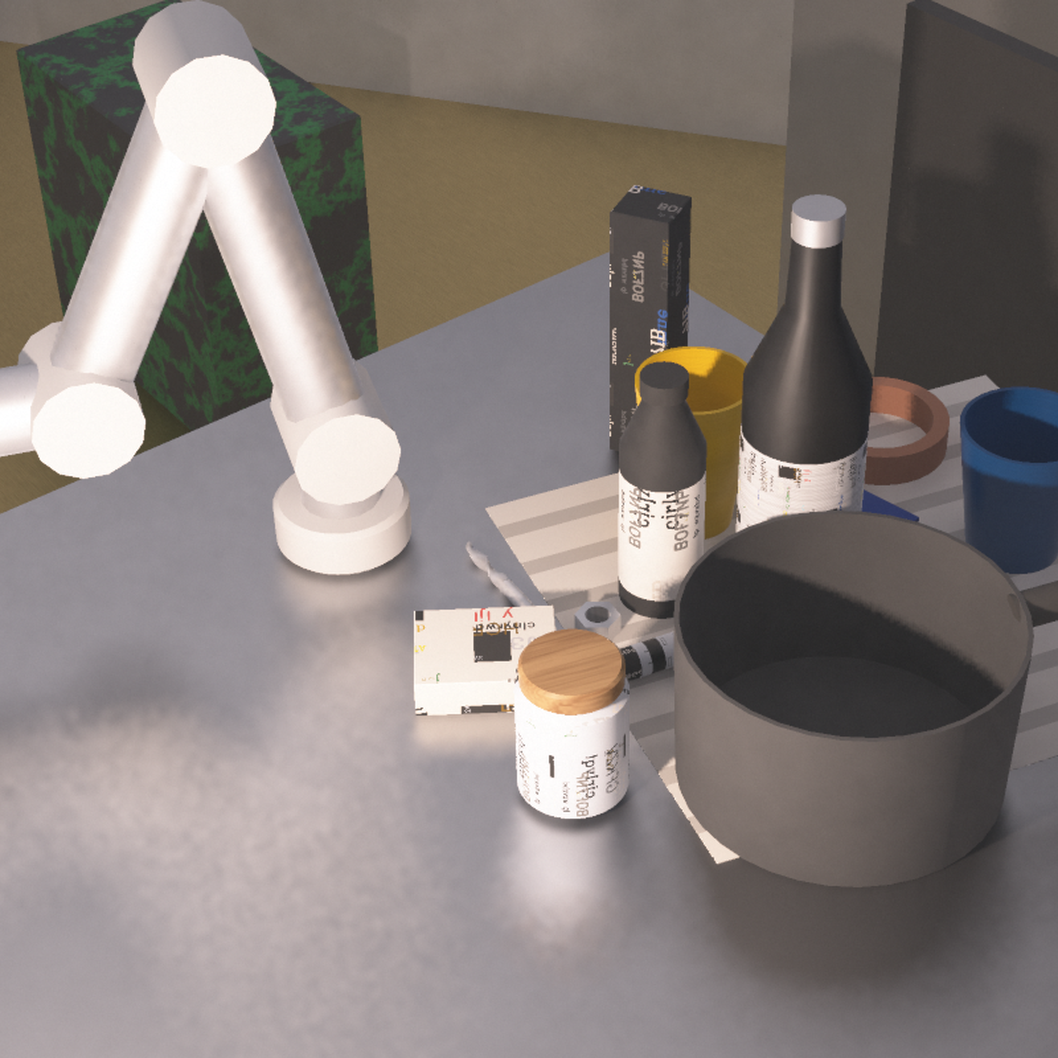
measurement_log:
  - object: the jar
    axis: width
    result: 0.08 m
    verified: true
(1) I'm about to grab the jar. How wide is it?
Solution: 0.08 m
